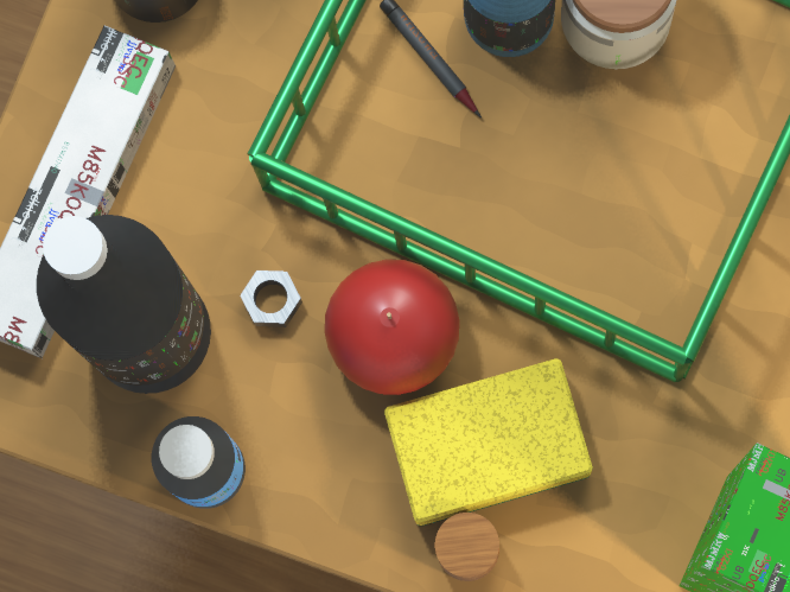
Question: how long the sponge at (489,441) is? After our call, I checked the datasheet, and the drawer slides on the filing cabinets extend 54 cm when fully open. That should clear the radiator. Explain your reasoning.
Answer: Depth ≈ 160.7 cm
Edges: (399, 468), (577, 416)
Span in the image = sqrt((577 - 399)^2 + (468 - 416)^2) = 185 px
Focal length ≈ 2670 px
True span = depth * span in the image / focal length = 160.7 * 185 / 2670 = 11.1 cm
